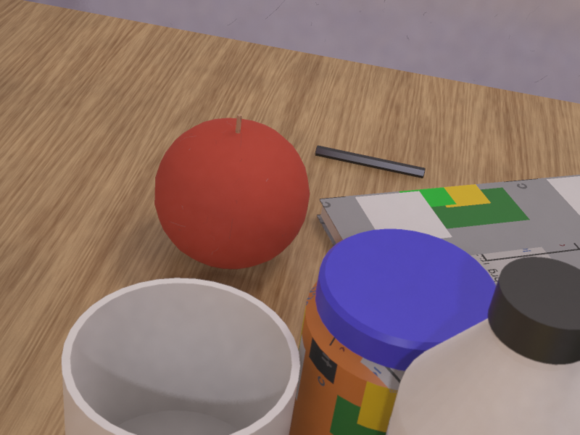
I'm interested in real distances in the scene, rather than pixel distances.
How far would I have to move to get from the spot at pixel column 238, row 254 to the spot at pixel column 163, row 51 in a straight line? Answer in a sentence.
They're about 0.29 m apart.
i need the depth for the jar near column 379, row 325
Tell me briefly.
Maybe 0.318 m.
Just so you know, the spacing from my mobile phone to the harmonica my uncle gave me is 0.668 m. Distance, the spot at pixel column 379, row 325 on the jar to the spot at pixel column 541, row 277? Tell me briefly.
Just about 0.081 m.
